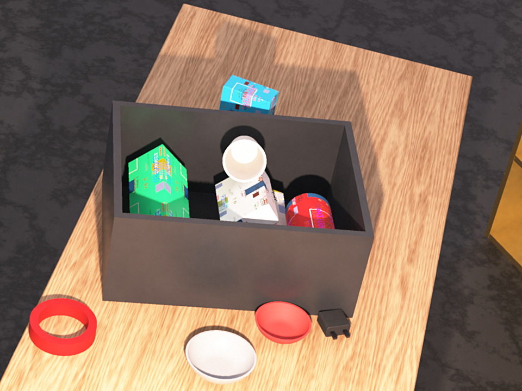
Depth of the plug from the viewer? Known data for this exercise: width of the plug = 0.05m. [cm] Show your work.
Physical size ~ 5.0 cm (given)
Opposite edges: (320, 326), (348, 322)
Size in pixels = sqrt((348 - 320)**2 + (326 - 322)**2) = 28 px
Focal length ~ 1640 px
Distance from the camera = focal length * physical size / size in pixels = 1640 * 5.0 / 28 = 292.9 cm
